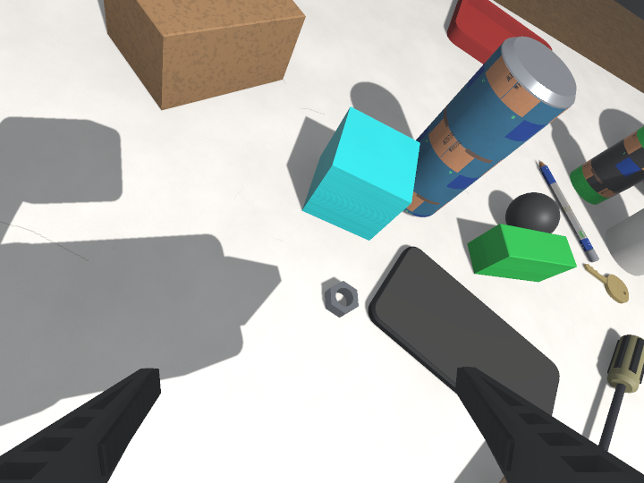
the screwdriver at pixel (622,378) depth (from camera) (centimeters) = 29.8
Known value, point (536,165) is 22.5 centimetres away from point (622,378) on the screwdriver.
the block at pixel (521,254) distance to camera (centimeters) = 28.1
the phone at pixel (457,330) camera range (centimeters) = 26.6
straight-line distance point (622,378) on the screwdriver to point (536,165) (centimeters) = 22.5
